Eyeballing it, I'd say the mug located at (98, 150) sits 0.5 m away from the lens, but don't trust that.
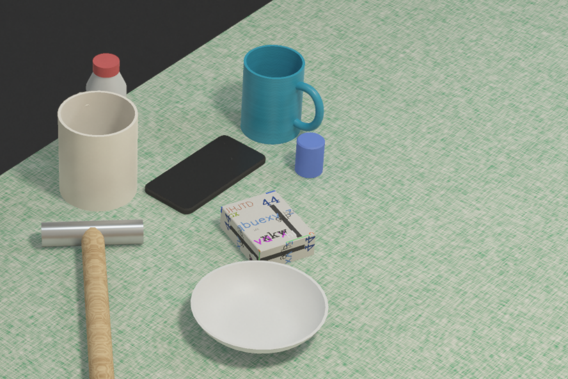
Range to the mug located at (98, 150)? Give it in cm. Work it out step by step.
Physical size ≈ 13.4 cm
Opposite edges: (97, 91), (97, 210)
Size in the image = 210 - 91 = 119 px
Focal length ≈ 2080 px
Distance = focal length × physical size / size in the image = 2080 × 13.4 / 119 = 234.2 cm
